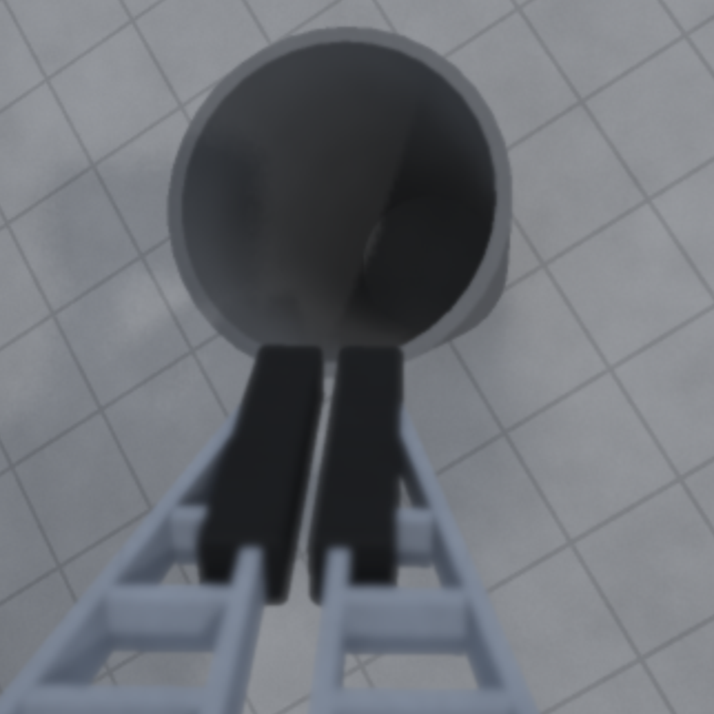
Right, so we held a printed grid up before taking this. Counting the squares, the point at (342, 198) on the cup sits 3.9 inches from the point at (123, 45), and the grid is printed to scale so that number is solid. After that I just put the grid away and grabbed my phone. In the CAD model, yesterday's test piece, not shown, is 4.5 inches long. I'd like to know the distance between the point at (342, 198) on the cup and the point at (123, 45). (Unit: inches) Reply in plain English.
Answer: The stated value is 3.9 inches.
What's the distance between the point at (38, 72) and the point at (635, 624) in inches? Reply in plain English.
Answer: It comes to 9 inches.
